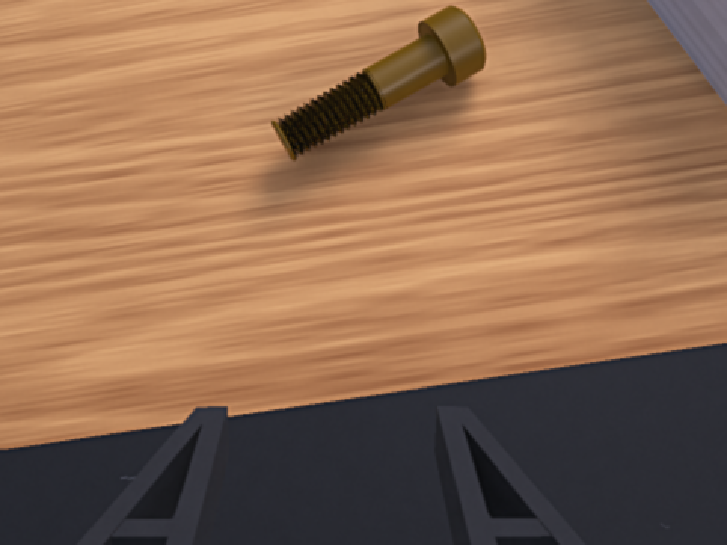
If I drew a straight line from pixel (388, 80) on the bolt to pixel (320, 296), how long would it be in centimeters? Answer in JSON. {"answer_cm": 4.7}
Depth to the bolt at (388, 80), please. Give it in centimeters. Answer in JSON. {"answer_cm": 15.3}
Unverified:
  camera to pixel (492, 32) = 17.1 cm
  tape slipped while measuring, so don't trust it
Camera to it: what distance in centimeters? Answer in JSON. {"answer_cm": 16.8}
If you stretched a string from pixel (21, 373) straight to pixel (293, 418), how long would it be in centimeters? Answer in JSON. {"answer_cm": 5.8}
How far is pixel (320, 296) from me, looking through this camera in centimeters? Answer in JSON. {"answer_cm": 15.6}
